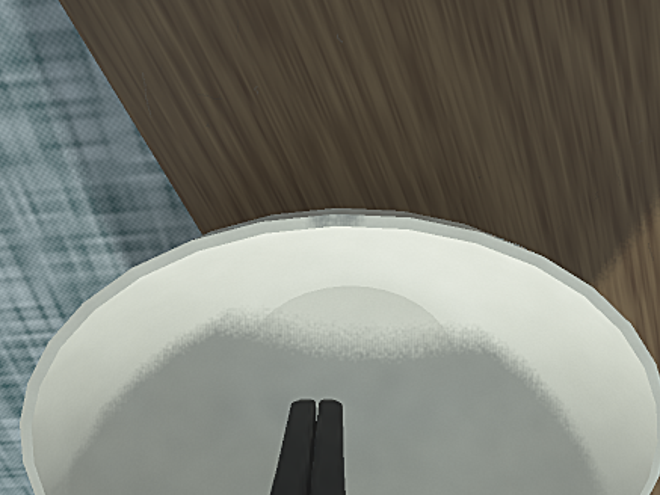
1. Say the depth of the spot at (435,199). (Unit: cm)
Roughly 18.2 cm.
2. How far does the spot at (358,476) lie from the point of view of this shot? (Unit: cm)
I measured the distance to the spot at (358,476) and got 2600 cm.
That 2600 cm doesn't fit this picture. I'd estimate 24.1 cm.
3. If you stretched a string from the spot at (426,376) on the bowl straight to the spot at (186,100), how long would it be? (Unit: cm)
Roughly 12.8 cm.
